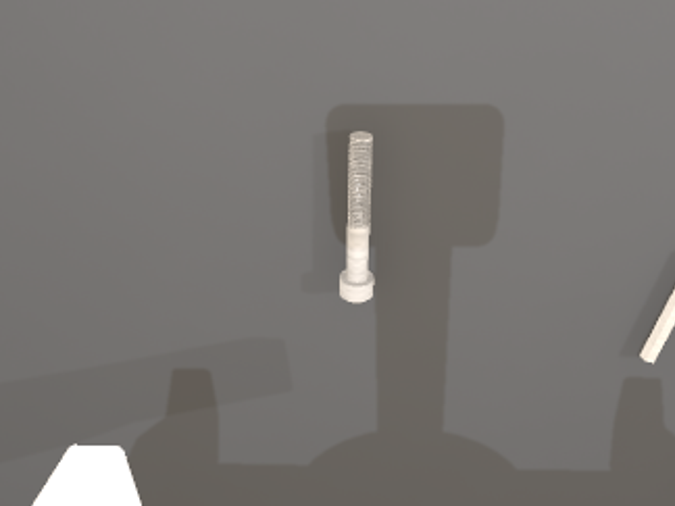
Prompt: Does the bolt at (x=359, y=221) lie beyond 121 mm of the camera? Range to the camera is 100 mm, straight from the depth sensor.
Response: nope

